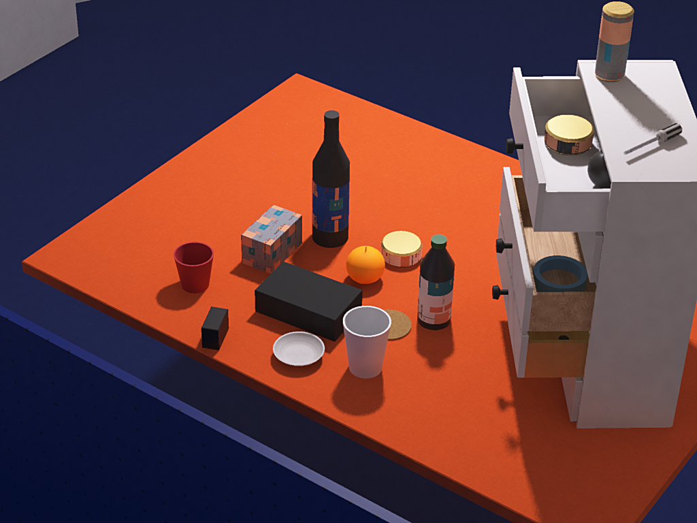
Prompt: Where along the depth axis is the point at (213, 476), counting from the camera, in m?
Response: It's 2.72 m away.

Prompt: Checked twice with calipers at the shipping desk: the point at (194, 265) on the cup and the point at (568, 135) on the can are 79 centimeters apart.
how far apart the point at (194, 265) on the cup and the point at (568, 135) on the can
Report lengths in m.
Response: 0.79 m, as you mentioned.

